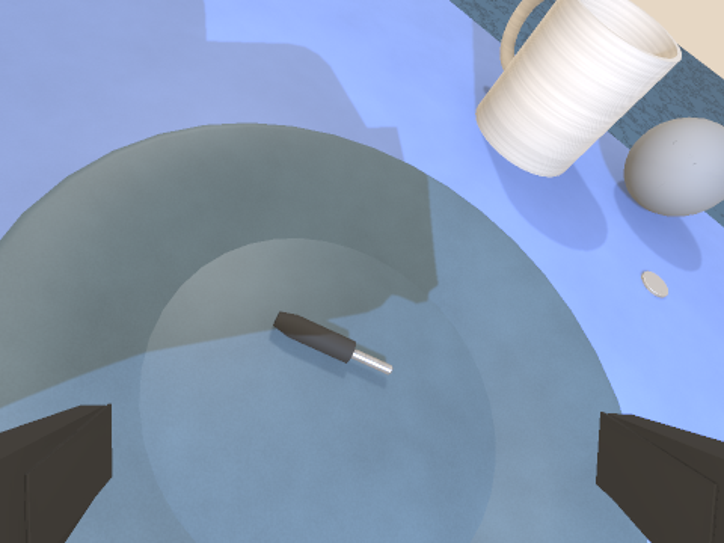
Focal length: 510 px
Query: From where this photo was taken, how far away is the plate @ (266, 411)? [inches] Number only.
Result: 7
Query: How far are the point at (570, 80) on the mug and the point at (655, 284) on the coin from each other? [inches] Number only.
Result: 5.4
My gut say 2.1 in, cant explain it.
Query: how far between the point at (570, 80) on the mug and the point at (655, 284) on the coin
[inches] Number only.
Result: 5.4
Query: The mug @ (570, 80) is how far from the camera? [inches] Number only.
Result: 12
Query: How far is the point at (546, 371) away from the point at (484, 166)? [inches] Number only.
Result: 5.9
